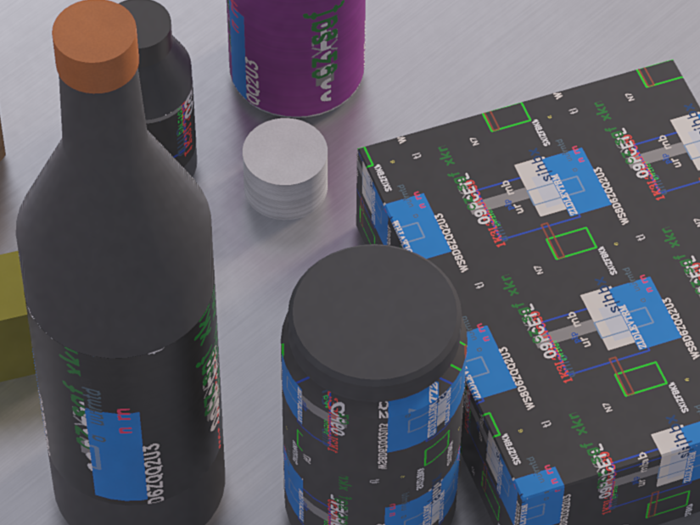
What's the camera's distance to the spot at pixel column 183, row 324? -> 111.5 cm or so.
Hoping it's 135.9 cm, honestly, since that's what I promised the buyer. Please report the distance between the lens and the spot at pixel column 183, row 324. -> About 111.5 cm from the camera.
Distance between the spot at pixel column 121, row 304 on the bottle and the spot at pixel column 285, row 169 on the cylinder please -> About 25.5 cm, straight-line.
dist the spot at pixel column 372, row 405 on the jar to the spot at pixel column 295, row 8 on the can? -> The distance is about 25.4 cm.
